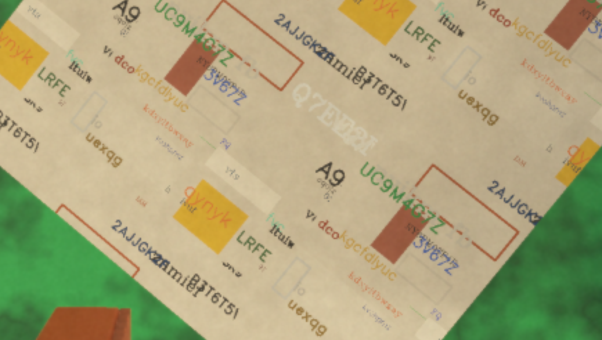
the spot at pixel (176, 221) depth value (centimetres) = 44
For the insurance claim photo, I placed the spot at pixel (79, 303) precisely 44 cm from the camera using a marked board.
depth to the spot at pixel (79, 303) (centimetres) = 44
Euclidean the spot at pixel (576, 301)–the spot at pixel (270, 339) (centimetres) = 11
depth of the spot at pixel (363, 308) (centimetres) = 43
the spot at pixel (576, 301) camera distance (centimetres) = 42
